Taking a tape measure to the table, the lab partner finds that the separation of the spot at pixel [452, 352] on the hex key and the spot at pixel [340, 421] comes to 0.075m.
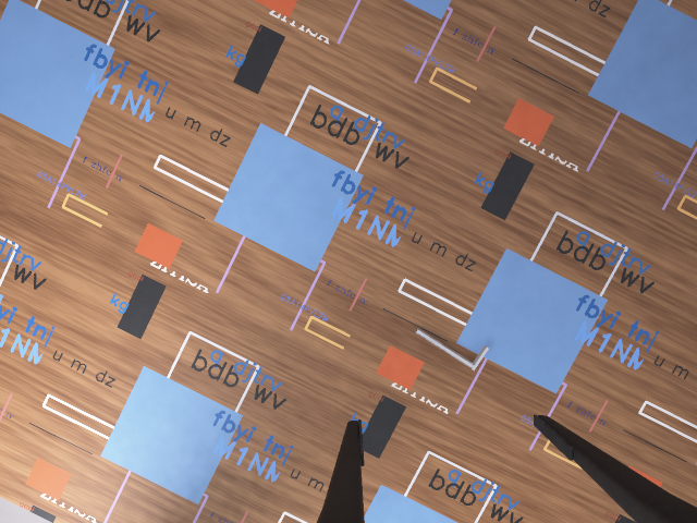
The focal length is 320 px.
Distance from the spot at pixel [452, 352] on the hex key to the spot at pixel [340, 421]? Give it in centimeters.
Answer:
You said it's 7.5 cm.
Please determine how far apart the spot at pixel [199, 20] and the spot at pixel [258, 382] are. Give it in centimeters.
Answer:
I get 20.3 cm.
